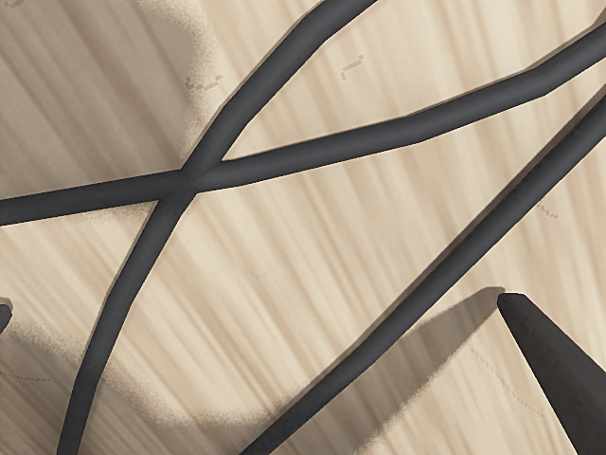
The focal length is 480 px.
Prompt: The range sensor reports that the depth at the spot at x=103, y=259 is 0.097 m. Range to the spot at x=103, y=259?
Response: 0.097 m.

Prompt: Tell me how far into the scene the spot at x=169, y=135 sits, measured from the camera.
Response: About 0.085 m.

